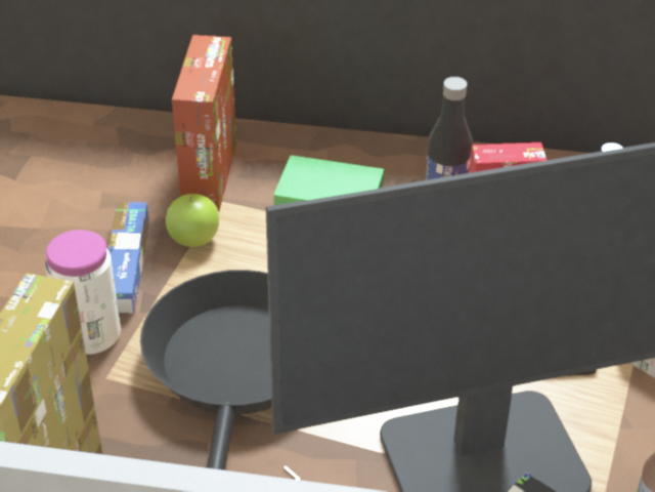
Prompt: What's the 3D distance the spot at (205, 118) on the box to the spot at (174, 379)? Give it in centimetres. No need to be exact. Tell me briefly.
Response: The distance is about 37 cm.

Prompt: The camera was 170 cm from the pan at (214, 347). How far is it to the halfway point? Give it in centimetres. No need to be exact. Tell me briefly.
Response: That comes to 85 cm.

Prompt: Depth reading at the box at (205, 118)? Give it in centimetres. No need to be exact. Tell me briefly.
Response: The depth is 181 cm.

